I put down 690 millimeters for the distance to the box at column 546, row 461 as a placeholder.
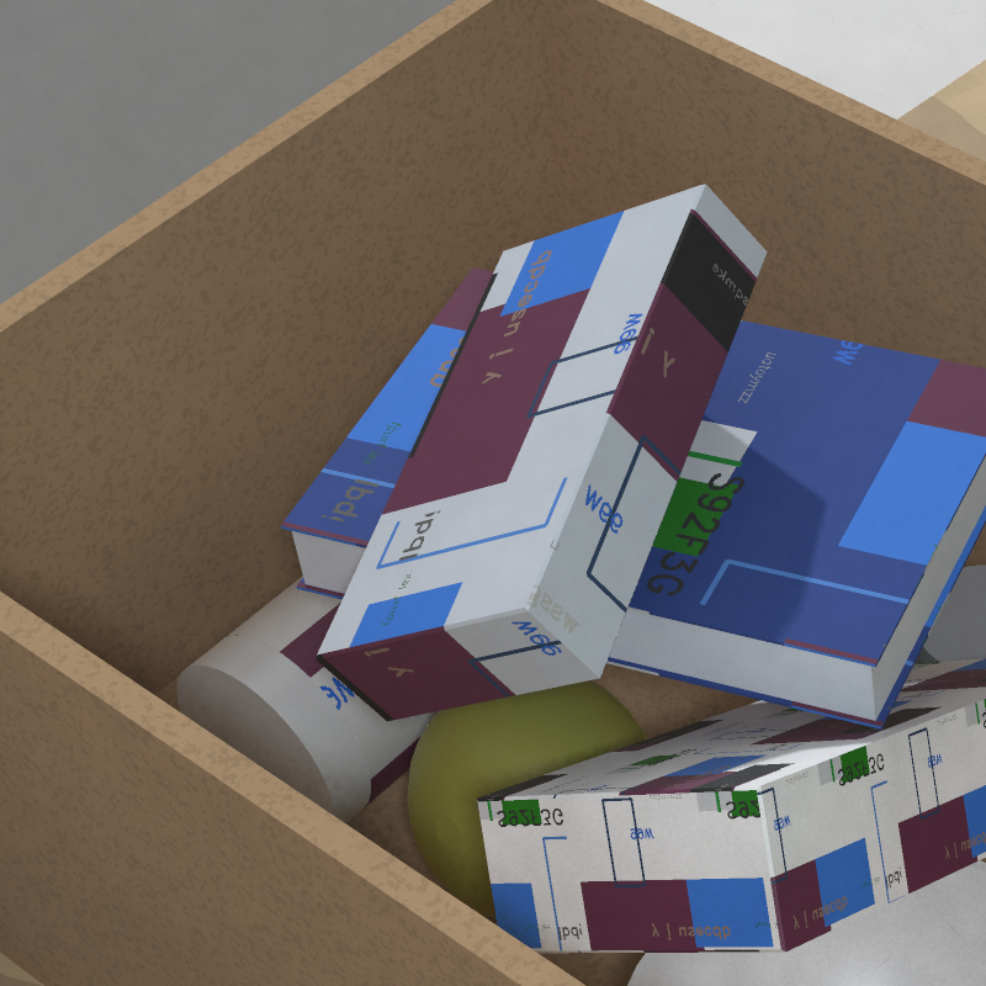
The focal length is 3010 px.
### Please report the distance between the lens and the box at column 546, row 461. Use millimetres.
765

